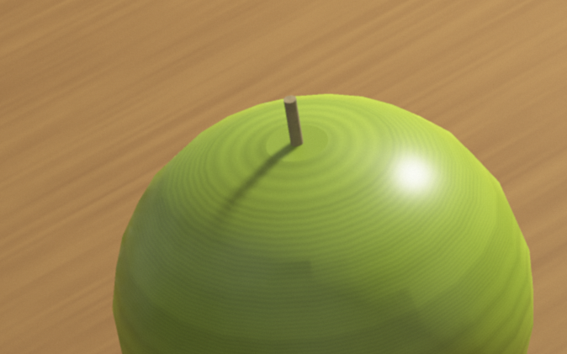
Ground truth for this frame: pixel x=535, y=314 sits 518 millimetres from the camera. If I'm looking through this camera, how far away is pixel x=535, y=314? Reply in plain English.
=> Relative to the camera, pixel x=535, y=314 sits at a depth of 518 millimetres.
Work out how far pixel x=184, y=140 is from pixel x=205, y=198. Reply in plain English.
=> Going straight from pixel x=184, y=140 to pixel x=205, y=198 covers 135 millimetres.
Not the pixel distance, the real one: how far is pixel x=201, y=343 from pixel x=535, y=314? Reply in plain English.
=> A string stretched from pixel x=201, y=343 to pixel x=535, y=314 would measure 98 millimetres.
